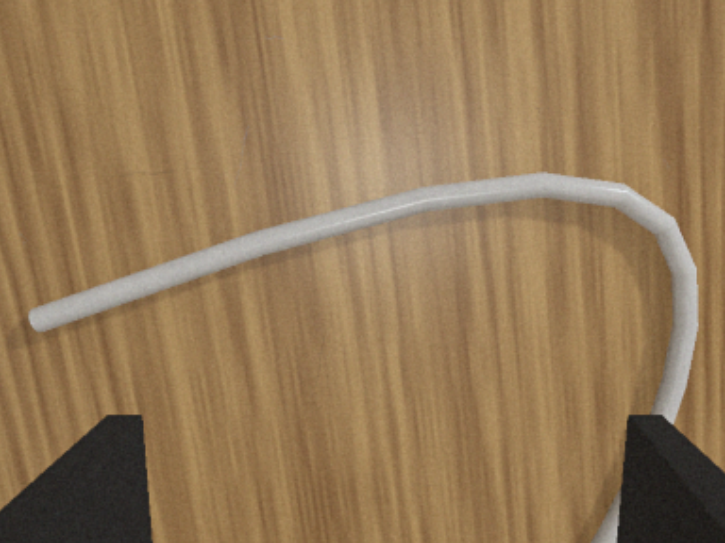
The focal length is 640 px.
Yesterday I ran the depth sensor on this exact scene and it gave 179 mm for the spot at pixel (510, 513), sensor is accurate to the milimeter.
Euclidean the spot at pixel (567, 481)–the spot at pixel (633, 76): 110 mm.
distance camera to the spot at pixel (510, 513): 179 mm.
